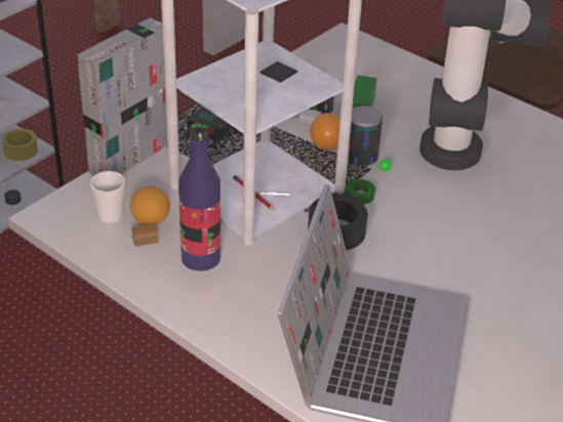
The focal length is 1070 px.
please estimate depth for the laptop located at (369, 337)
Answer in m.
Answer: 1.87 m
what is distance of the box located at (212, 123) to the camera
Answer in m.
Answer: 2.33 m
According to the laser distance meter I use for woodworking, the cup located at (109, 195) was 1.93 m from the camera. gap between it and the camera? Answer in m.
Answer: 1.93 m
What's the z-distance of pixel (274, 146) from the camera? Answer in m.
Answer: 2.18 m
